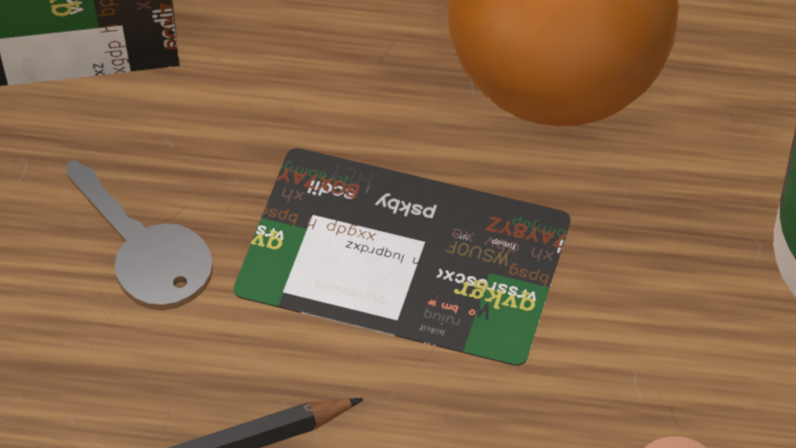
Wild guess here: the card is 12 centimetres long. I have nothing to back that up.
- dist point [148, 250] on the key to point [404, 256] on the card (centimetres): 7
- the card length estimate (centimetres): 9
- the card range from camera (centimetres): 67
